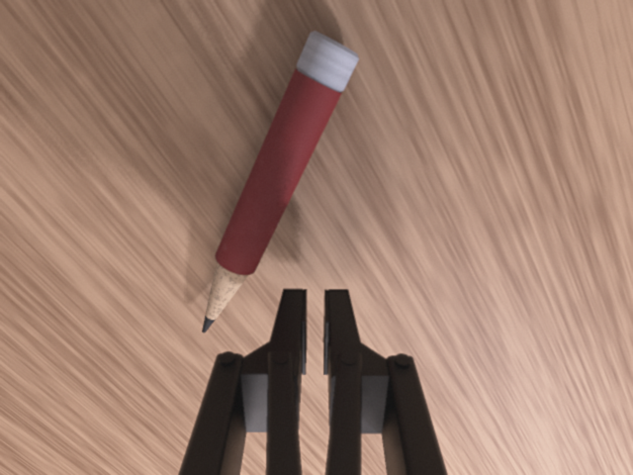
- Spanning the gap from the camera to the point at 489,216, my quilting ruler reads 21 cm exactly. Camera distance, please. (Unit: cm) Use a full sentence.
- The point at 489,216 sits 21 cm from the camera.
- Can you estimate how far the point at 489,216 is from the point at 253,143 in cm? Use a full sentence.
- The 3D distance between the point at 253,143 and the point at 489,216 comes to 12.5 cm.
